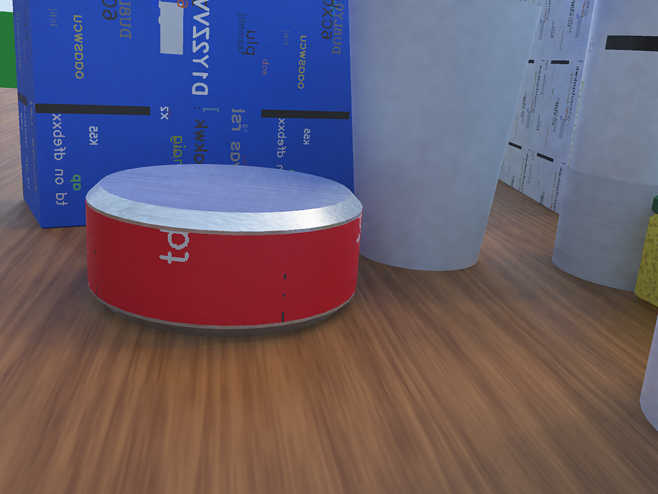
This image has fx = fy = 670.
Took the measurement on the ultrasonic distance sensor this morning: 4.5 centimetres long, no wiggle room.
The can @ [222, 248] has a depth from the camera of 17.2 centimetres.
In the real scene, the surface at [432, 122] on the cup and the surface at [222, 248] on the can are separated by 10 centimetres, point to point.
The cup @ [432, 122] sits 23.5 centimetres from the camera.
